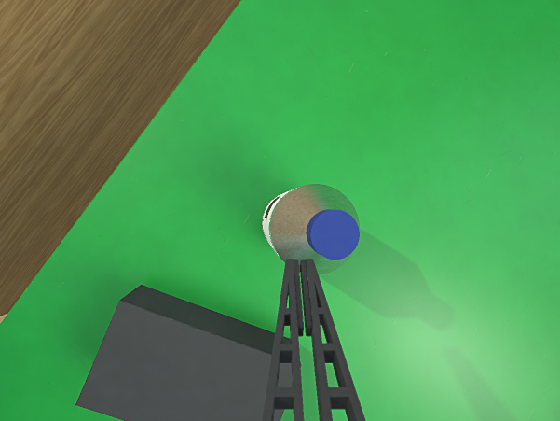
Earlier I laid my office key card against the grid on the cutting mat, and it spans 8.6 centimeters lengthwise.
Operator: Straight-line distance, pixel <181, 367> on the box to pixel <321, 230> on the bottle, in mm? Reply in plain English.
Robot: It comes to 191mm.
